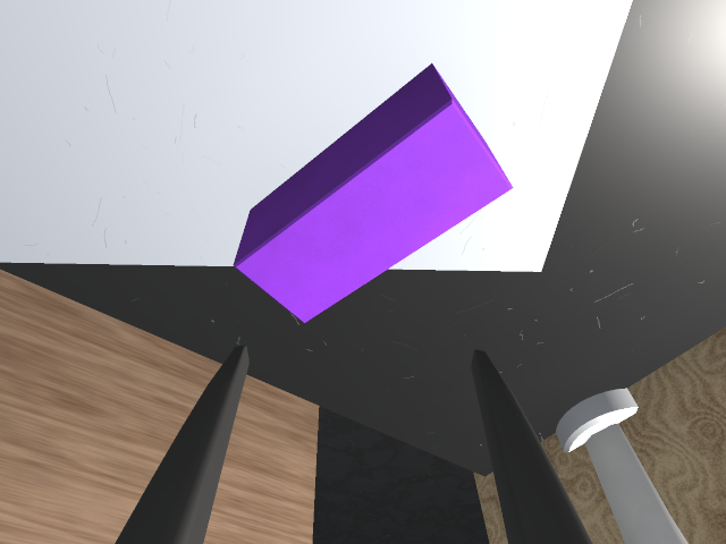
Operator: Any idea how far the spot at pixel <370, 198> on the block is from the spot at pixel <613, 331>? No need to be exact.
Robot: approximately 22 cm
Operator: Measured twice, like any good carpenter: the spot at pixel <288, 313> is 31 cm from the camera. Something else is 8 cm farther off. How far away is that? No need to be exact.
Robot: 39 cm
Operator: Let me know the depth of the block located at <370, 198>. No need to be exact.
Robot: approximately 20 cm
